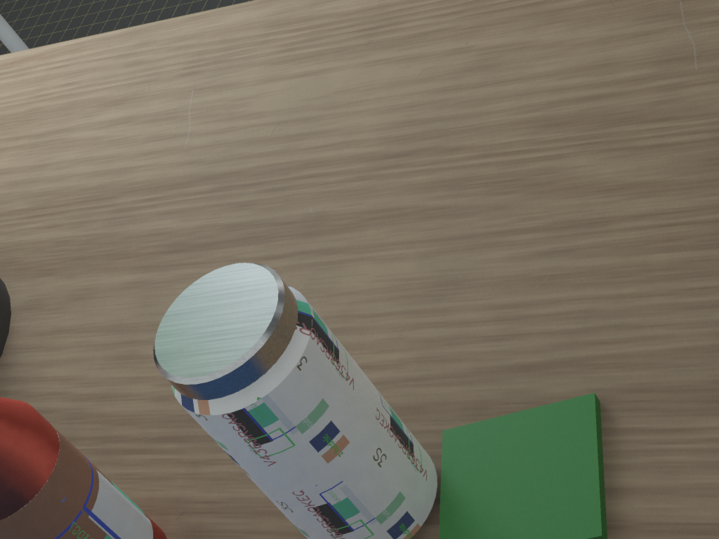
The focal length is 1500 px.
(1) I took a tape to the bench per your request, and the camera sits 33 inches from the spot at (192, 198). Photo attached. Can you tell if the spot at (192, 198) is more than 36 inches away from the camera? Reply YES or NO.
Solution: NO
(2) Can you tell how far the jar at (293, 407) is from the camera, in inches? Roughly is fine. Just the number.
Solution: 21
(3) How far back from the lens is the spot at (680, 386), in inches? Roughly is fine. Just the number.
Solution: 23
